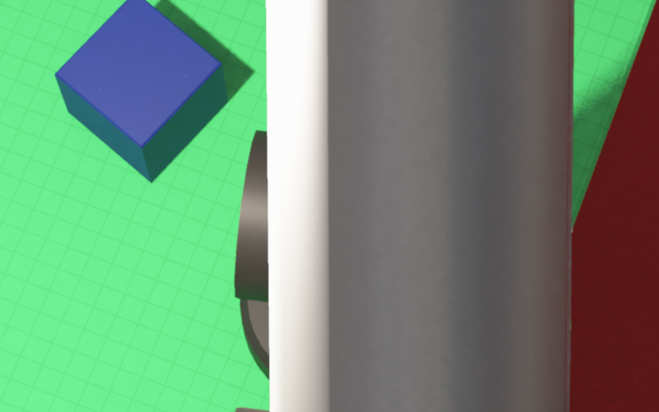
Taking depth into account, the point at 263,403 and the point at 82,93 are 17 centimetres apart.
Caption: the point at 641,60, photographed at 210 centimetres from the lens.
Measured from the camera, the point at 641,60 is 210 centimetres away.
